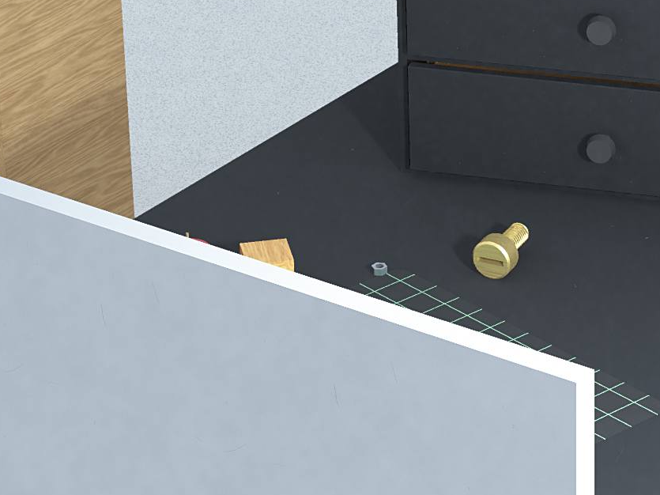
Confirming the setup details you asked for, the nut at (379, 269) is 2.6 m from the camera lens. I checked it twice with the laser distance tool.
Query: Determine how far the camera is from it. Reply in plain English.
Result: The z-distance from the camera to the nut at (379, 269) is 2.6 m.
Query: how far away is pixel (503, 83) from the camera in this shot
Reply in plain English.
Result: Along the camera's viewing axis, pixel (503, 83) is 2.68 m out.
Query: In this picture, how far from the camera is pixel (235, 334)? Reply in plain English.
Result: Measured from the camera, pixel (235, 334) is 1.93 m away.
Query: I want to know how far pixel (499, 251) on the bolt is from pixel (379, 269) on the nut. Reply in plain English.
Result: The straight-line distance between pixel (499, 251) on the bolt and pixel (379, 269) on the nut is 0.09 m.
